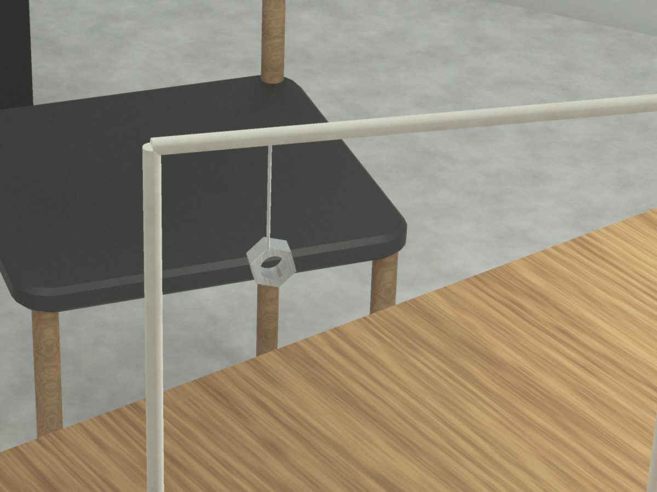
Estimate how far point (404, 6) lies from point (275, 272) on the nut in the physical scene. 2.7 m
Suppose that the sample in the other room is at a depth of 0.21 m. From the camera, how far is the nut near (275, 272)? 1.35 m
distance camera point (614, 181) 3.46 m
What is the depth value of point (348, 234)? 2.38 m
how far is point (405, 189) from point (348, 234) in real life 1.05 m
